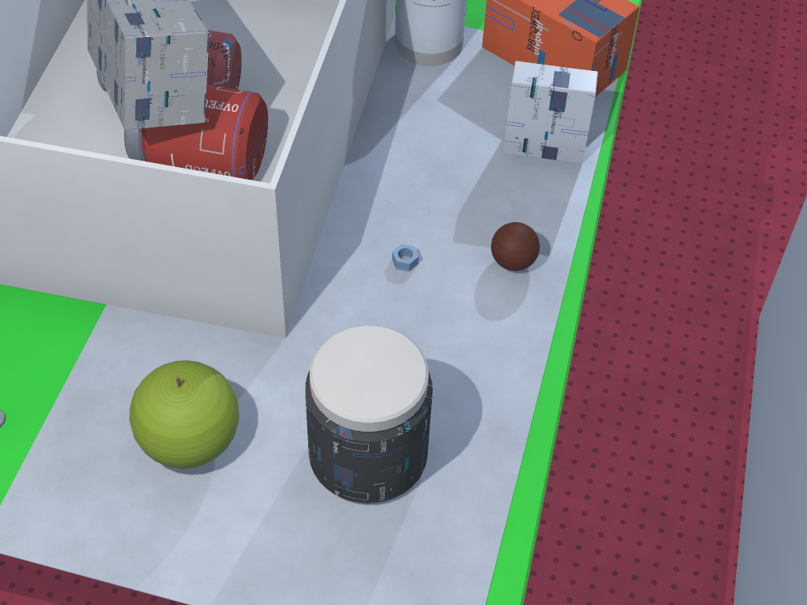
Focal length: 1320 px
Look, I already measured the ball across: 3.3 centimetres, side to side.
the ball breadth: 3.3 centimetres
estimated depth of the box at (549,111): 95.6 centimetres
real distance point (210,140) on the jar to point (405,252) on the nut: 15.7 centimetres
